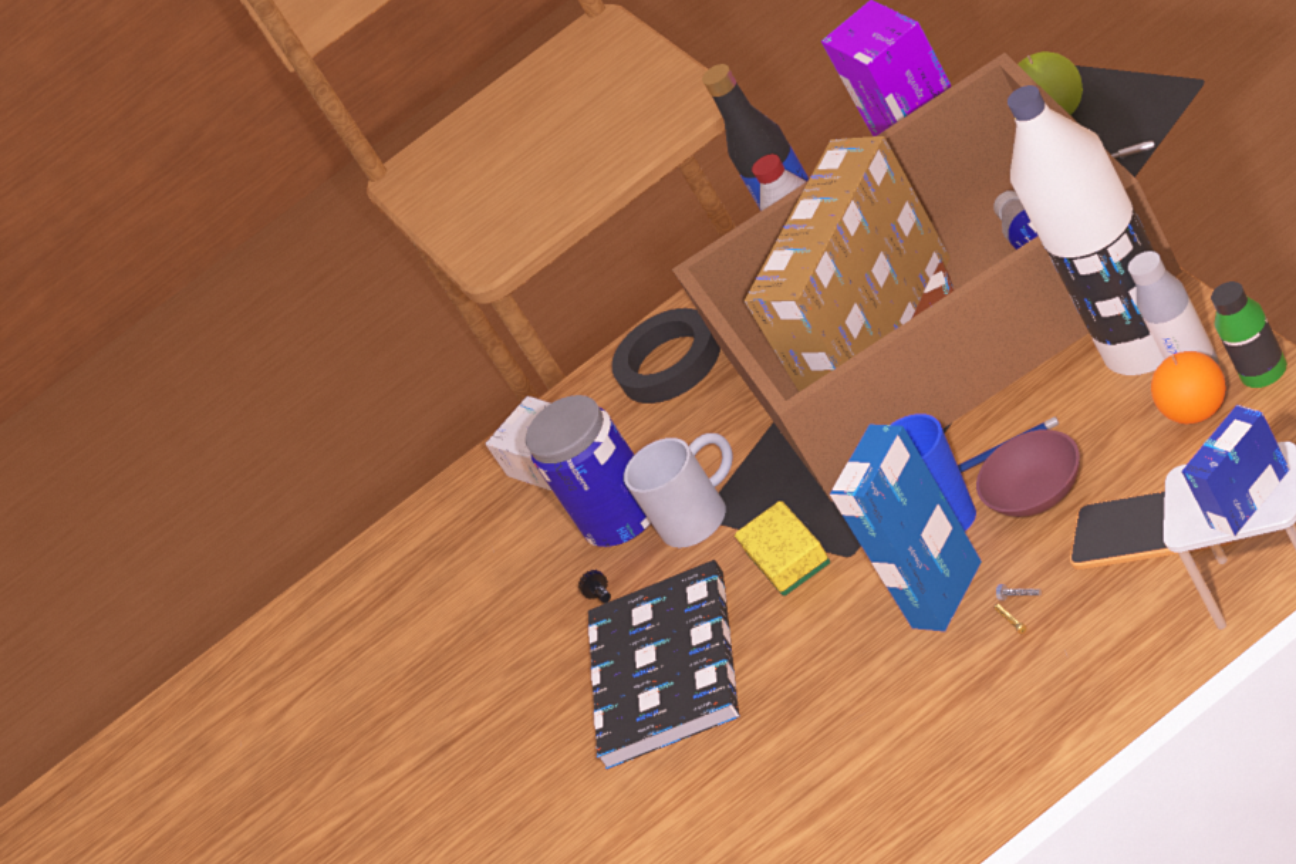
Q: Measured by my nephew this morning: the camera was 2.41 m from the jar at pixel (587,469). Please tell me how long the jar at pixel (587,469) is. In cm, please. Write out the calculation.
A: Depth = 241.0 cm (given)
Edge pixels: (548, 405), (636, 536)
Span in pixels = sqrt((636 - 548)^2 + (536 - 405)^2) = 158 px
Focal length: about 3270 px
True span = depth * span in pixels / focal length = 241.0 * 158 / 3270 = 11.6 cm
